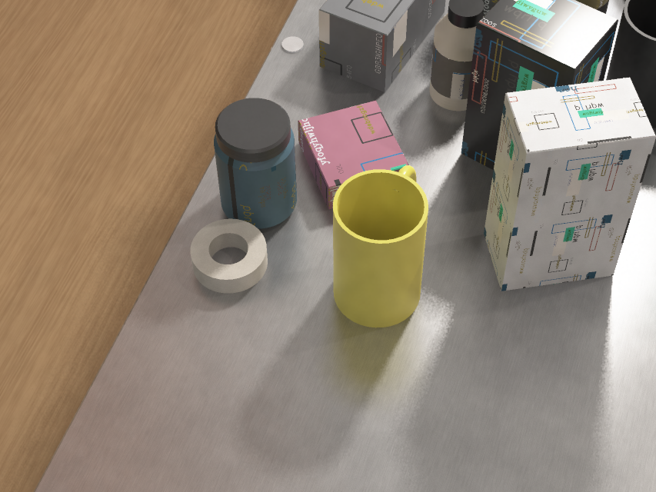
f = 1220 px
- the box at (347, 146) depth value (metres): 1.037
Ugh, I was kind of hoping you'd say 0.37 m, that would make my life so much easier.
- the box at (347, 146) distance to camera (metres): 1.037
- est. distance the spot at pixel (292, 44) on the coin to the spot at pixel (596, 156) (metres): 0.387
